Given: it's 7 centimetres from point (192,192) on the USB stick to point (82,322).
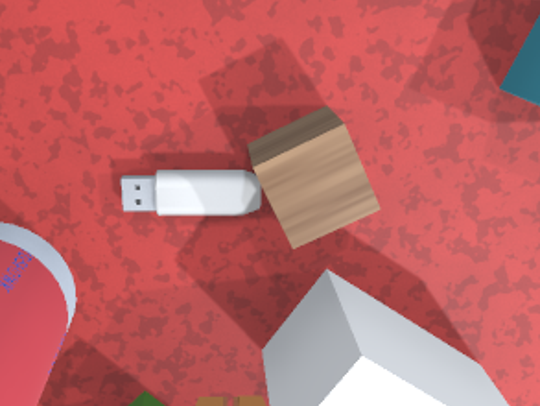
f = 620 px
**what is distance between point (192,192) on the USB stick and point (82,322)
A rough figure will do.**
7 centimetres

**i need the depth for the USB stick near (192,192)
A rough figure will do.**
Roughly 21 centimetres

